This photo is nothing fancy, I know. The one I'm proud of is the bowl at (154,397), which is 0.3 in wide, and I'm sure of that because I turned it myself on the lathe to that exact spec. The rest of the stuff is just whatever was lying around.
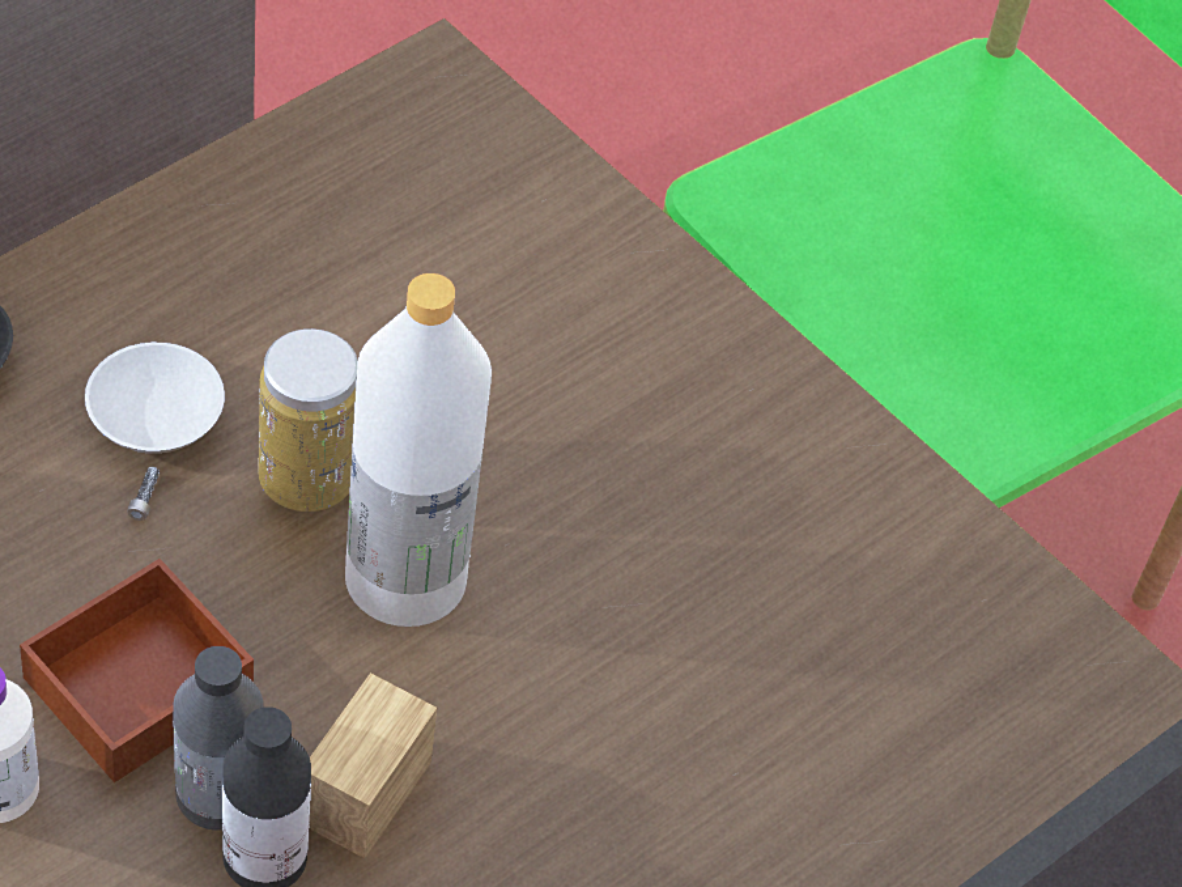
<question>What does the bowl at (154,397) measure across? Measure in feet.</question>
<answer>It looks closer to 0.3ft, so I'd double-check that 0.3 in.</answer>
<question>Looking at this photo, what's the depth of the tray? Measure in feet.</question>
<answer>approximately 6.4ft</answer>
